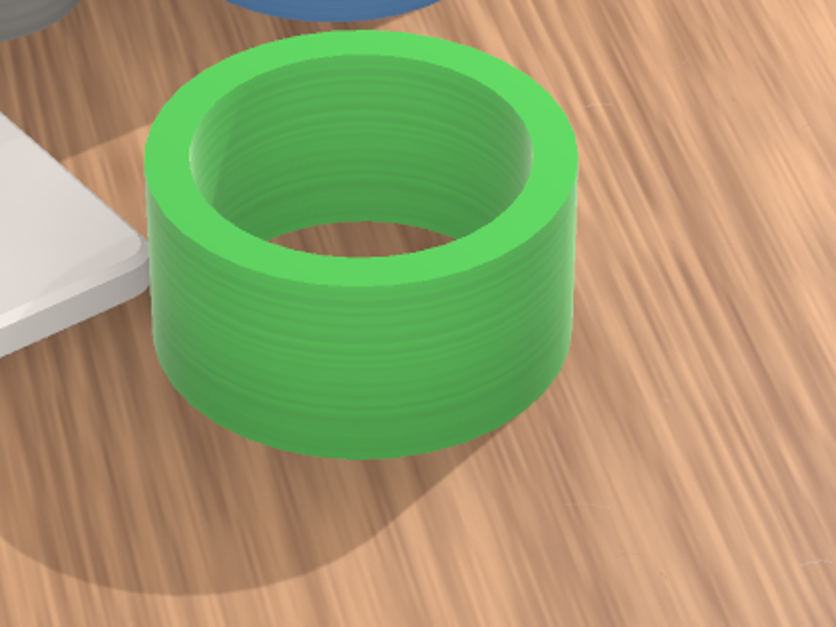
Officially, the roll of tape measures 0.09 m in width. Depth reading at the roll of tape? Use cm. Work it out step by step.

Actual span = 9.0 cm (your figure)
Edges: (148, 244), (574, 244)
Apparent span = 574 − 148 = 426 px
Focal length ≈ 3680 px
Depth = focal length × actual span / apparent span = 3680 × 9.0 / 426 = 77.7 cm
